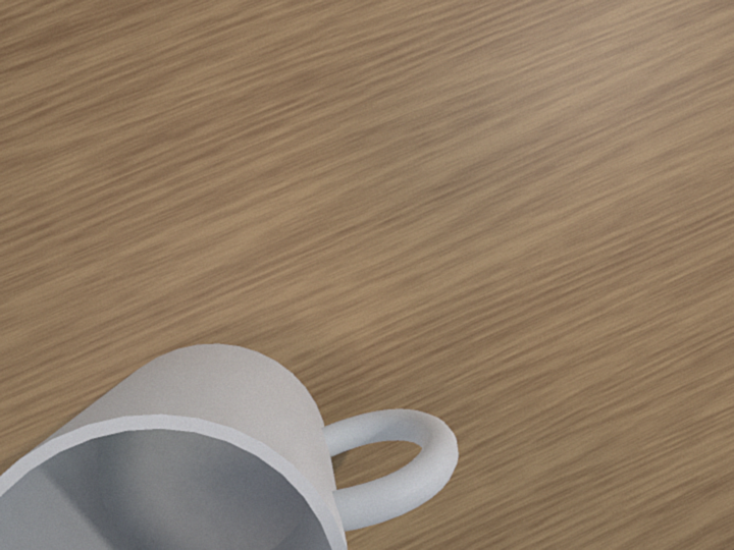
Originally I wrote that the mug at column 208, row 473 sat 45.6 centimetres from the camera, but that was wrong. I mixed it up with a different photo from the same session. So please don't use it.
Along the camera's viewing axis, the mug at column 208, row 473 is 22.1 centimetres out.
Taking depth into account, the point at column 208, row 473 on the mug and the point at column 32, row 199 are 11.5 centimetres apart.
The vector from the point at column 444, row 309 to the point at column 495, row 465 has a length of 6.5 centimetres.
